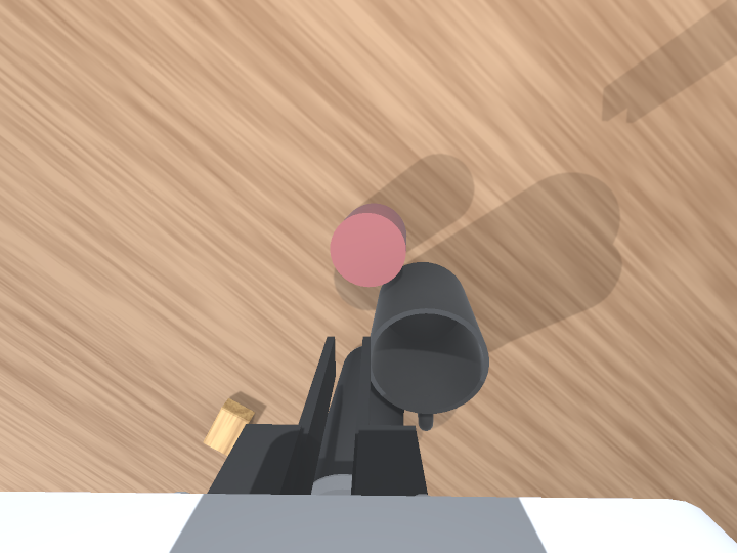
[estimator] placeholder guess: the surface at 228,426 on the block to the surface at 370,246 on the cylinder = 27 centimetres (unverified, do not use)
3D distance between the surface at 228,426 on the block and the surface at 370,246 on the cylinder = 22.7 centimetres.
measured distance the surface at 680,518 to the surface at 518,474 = 34 centimetres.
